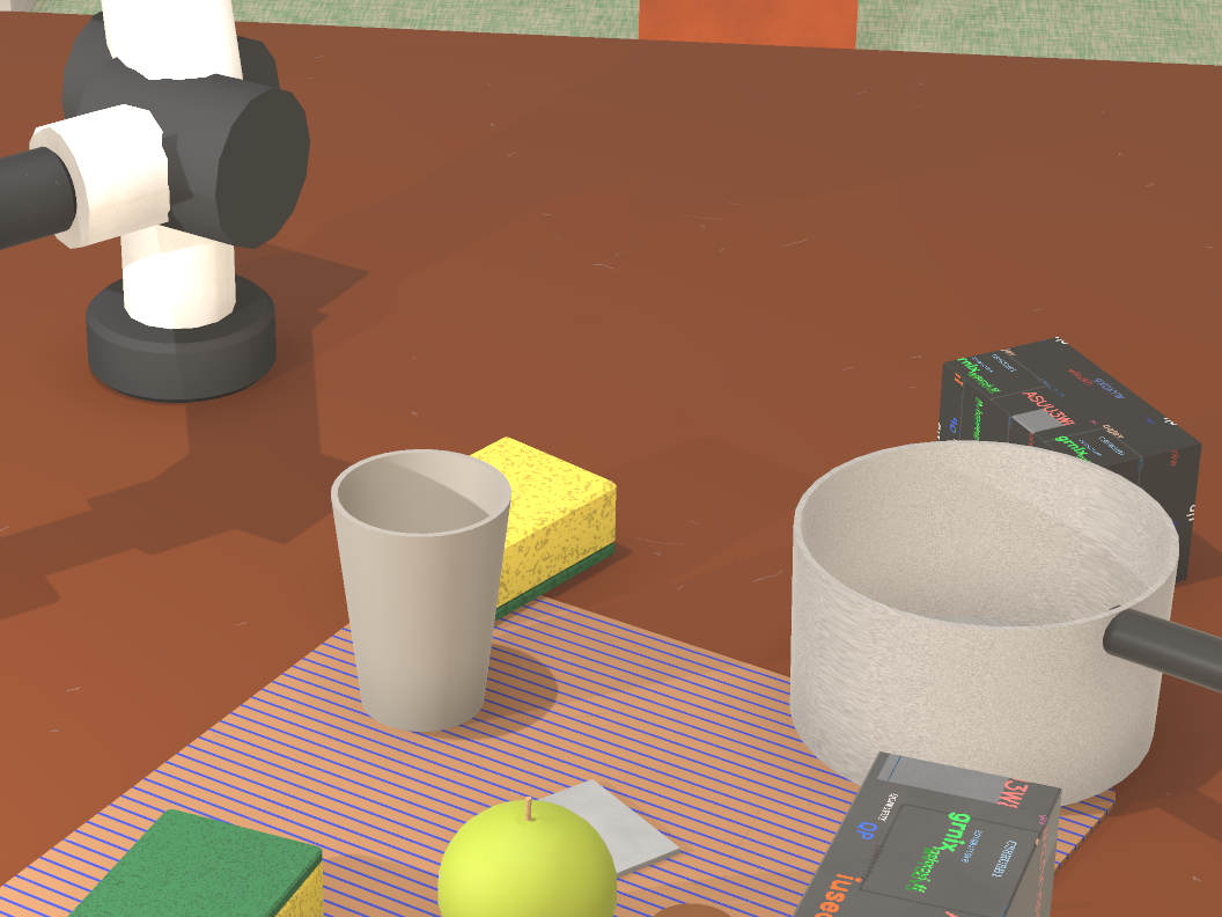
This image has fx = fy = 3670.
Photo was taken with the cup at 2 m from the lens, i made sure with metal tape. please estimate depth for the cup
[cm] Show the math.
Depth = 200.0 cm (from the question)
Answer: 200.0 cm
